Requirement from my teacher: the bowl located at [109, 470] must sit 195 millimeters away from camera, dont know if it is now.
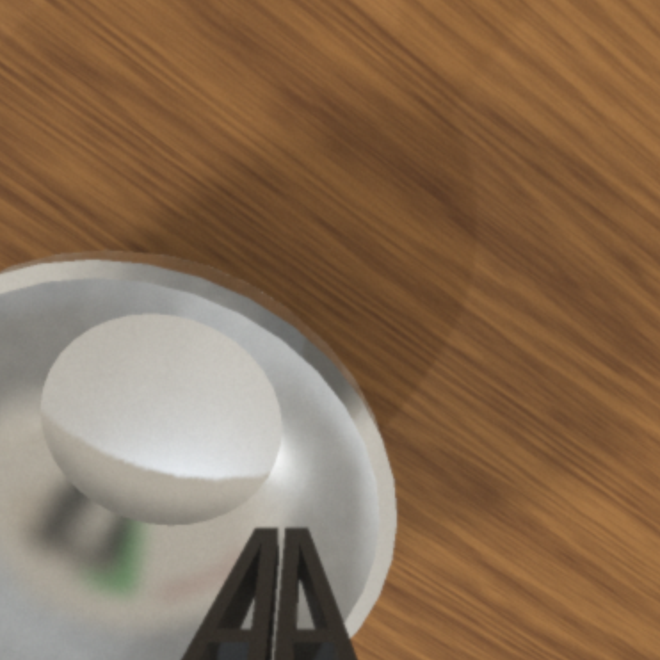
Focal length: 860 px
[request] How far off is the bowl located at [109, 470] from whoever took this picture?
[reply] 185 millimeters
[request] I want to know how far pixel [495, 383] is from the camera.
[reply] 179 millimeters
